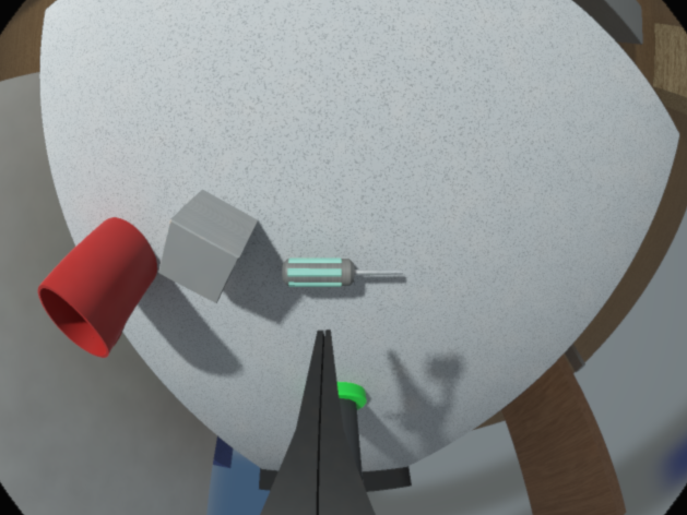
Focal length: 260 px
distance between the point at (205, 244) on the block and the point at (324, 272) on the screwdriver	8.7 cm
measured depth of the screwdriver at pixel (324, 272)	18.8 cm
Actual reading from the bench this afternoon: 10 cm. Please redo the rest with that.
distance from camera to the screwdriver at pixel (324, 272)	10 cm
